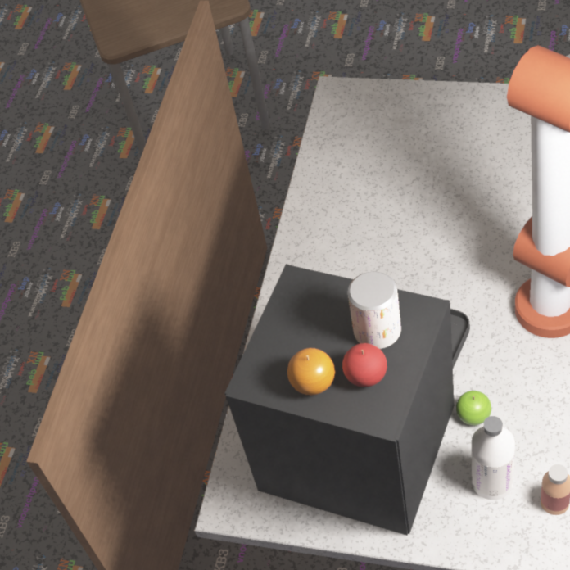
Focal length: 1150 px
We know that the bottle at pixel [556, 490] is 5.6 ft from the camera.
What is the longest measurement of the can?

Roughly 0.4 ft.

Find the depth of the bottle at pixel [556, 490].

5.6 ft.

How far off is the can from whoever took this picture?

Roughly 5.1 ft.

